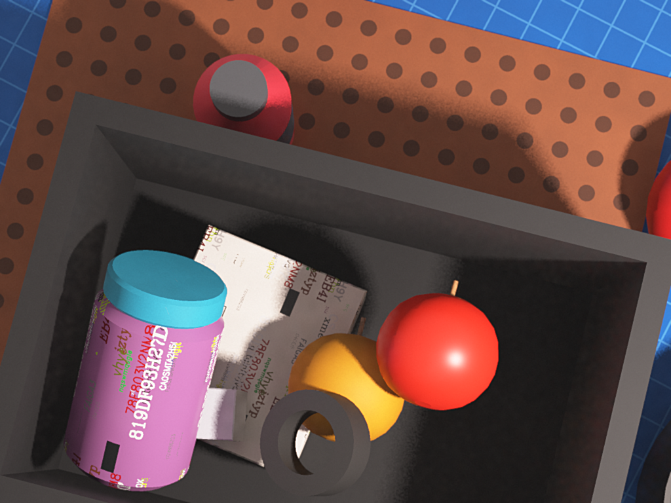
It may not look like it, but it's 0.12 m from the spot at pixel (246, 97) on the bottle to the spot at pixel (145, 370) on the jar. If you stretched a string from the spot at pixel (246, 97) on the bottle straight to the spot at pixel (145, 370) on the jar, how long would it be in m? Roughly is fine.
0.12
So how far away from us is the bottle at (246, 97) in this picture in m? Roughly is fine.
0.66
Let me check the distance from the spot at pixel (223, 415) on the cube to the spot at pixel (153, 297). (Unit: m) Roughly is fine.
0.08
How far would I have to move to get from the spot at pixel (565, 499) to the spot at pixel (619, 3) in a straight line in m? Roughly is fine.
0.23
